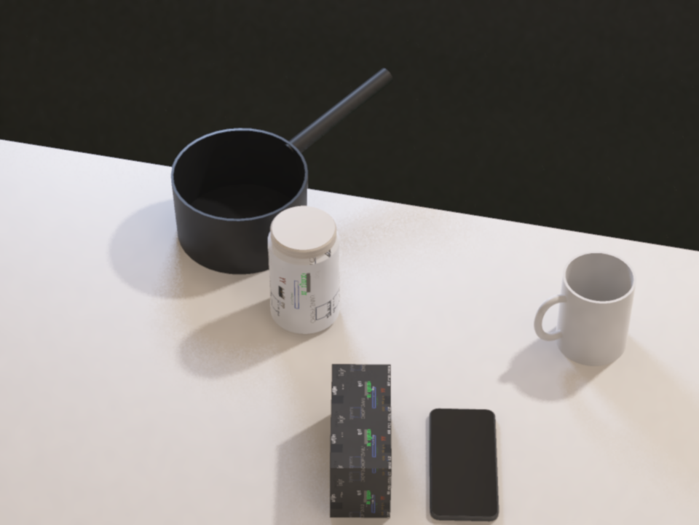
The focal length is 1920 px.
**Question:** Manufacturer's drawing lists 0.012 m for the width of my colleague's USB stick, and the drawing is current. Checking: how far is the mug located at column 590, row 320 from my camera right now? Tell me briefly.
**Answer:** Looks like 2.23 m.

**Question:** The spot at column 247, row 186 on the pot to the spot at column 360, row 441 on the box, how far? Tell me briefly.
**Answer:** Looks like 0.52 m.

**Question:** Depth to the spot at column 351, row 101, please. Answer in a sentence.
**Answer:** The spot at column 351, row 101 sits about 2.45 m away.

